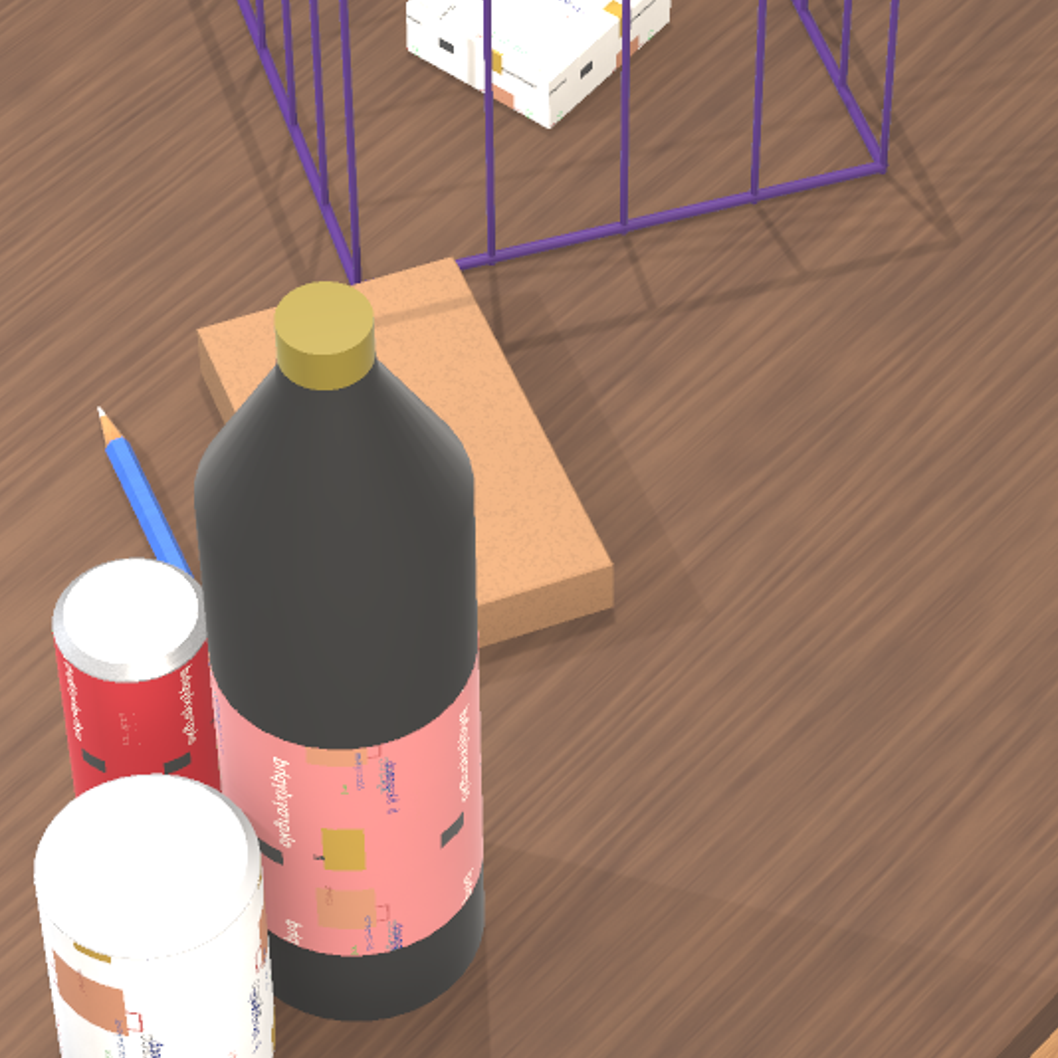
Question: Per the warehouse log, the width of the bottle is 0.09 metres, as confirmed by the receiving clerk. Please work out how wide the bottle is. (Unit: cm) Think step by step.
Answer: Real size = 9.0 cm (as stated)
No estimate is needed, so the answer is 9.0 cm.
